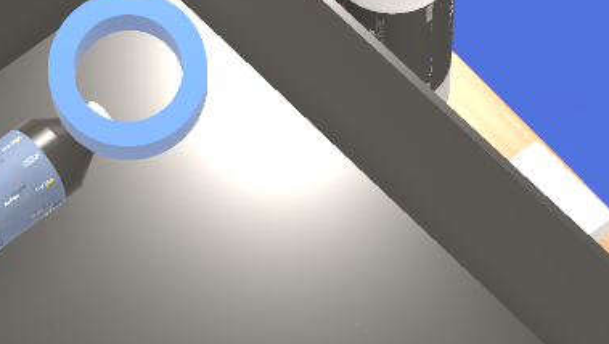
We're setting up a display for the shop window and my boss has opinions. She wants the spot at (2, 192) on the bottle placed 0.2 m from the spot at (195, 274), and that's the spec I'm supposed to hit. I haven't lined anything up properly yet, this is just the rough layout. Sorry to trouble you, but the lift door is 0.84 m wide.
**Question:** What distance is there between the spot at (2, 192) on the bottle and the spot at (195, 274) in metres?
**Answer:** 0.15 m

